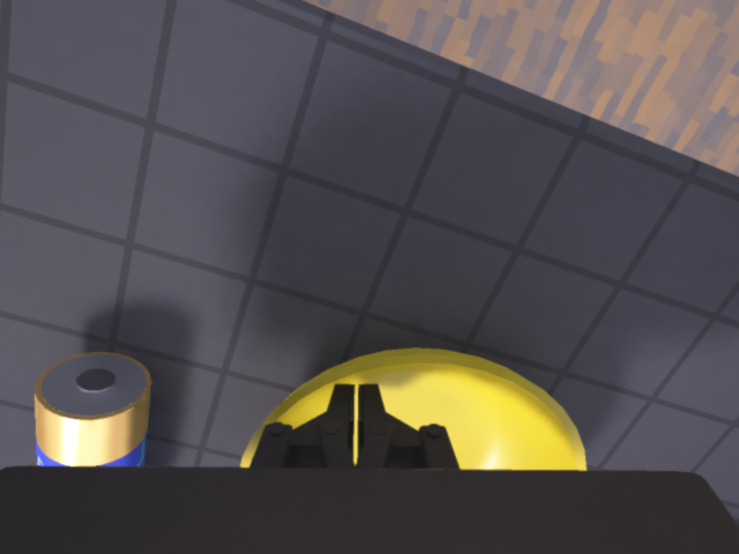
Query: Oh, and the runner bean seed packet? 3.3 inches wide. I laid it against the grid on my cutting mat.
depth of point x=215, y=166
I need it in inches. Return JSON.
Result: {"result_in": 6}
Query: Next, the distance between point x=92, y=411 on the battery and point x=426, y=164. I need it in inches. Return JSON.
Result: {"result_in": 4.9}
